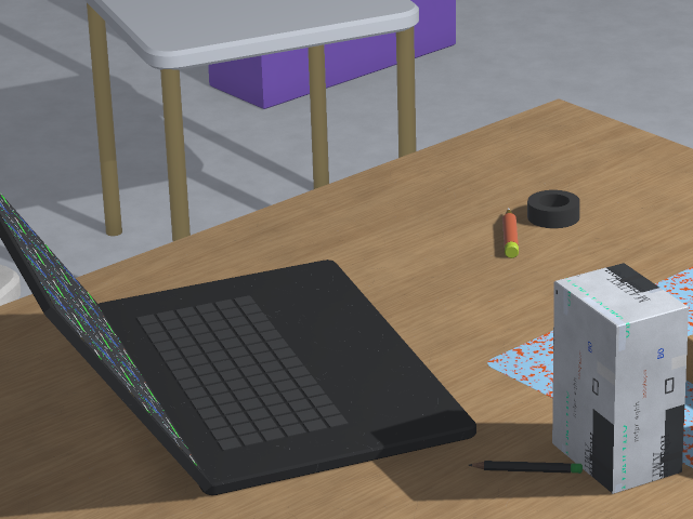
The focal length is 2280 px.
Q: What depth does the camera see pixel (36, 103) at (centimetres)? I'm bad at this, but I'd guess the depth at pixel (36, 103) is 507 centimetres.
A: approx. 442 centimetres
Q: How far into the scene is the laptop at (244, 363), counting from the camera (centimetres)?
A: approx. 203 centimetres
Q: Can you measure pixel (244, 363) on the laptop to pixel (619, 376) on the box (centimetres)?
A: approx. 39 centimetres
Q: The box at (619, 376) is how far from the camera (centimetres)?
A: approx. 179 centimetres
